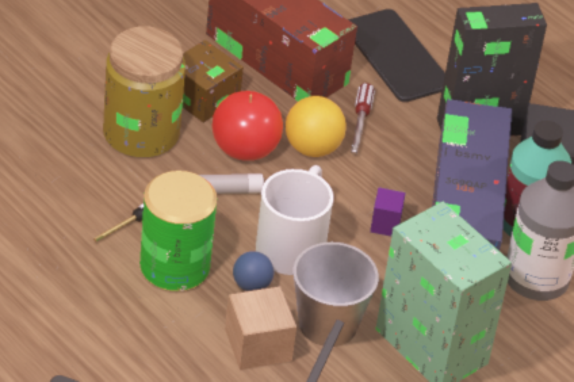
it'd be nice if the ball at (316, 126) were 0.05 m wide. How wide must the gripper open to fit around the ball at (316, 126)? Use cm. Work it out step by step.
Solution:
Depth: about 243.9 cm
Opposite edges: (286, 126), (345, 126)
Apparent size = 345 - 286 = 59 px
Focal length: about 2230 px
Actual size = depth * apparent size / focal length = 243.9 * 59 / 2230 = 6.5 cm
